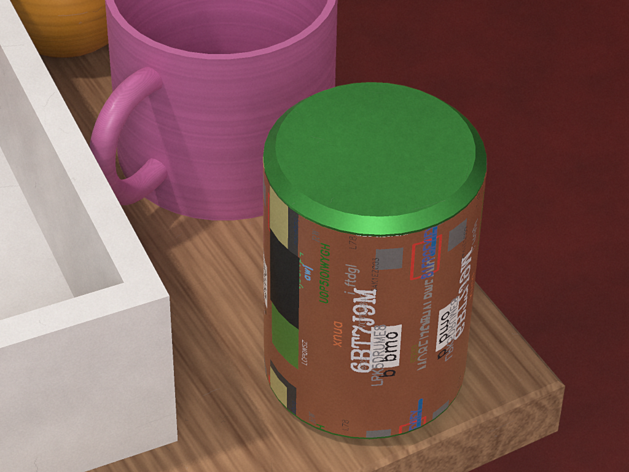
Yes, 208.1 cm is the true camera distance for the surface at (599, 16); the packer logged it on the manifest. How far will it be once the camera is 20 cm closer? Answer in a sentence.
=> Going by the figure you gave, it's 188.1 cm.
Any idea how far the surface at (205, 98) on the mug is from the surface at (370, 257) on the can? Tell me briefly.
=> 13.2 cm
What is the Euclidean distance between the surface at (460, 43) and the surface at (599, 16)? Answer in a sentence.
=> It comes to 16.3 cm.
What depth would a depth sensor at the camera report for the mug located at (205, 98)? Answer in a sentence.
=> It's 71 cm away.
